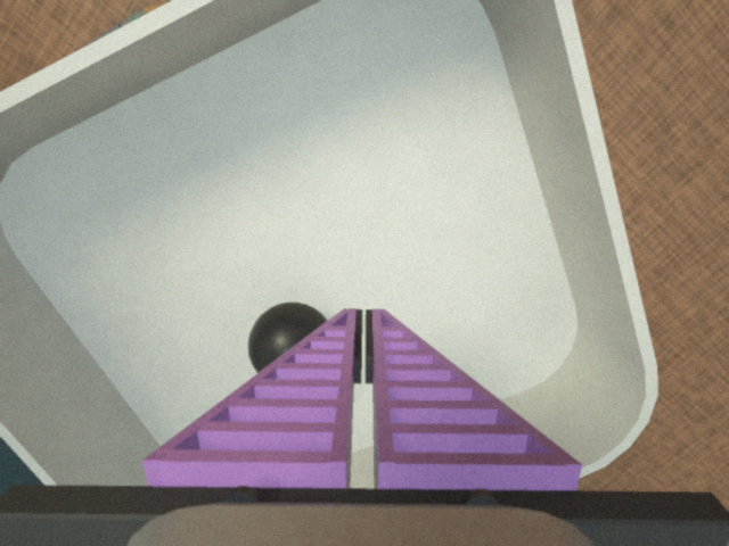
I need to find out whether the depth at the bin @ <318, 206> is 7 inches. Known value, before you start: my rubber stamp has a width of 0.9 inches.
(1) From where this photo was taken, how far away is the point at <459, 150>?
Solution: about 7.7 inches
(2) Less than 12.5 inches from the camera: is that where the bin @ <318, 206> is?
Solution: yes
